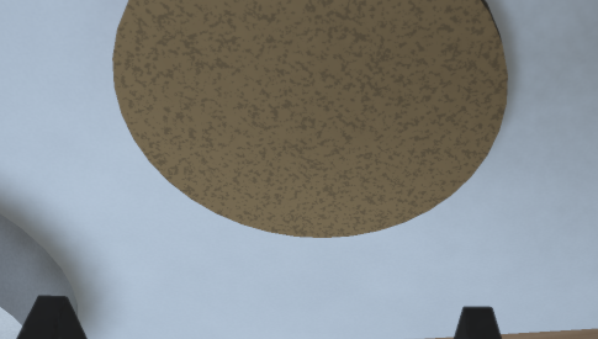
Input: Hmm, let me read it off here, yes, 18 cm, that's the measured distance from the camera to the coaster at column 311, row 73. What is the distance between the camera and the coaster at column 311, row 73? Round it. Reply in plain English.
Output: The camera is 18 cm from the coaster at column 311, row 73.
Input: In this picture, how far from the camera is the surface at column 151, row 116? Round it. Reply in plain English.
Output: 20 cm.
